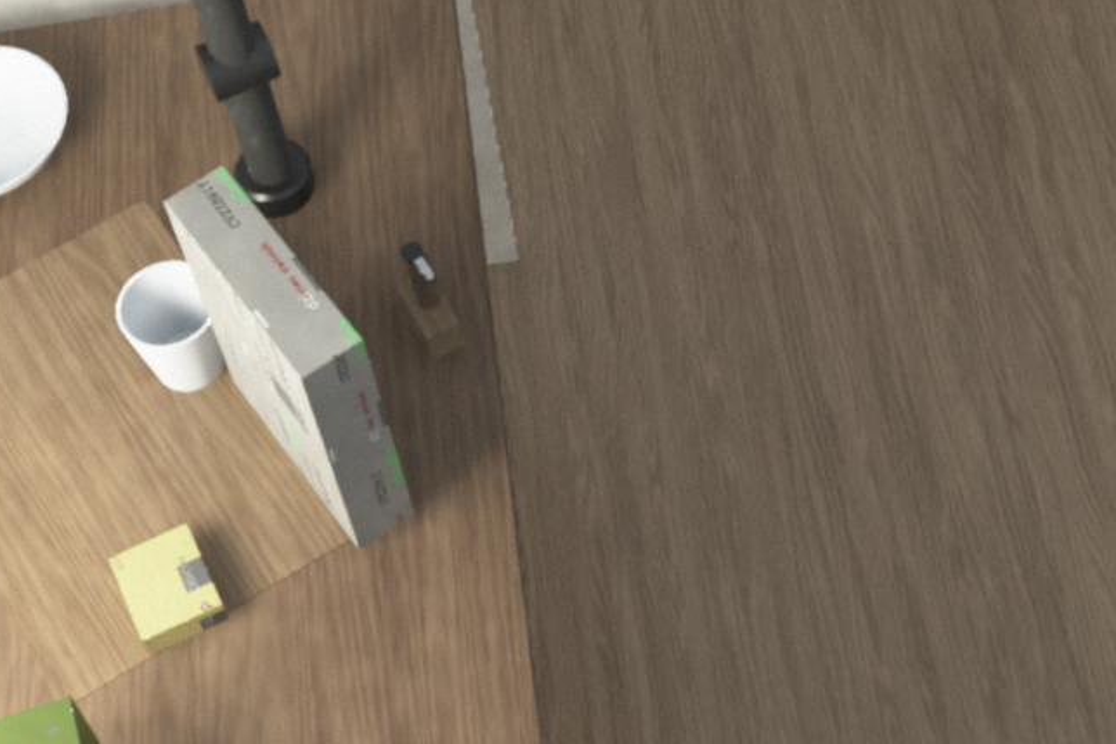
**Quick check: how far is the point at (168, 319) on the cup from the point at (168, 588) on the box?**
about 0.26 metres

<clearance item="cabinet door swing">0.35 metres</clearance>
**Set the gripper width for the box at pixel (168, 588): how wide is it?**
about 0.07 metres

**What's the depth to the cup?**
about 2.09 metres

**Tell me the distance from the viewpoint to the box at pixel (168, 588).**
about 1.94 metres

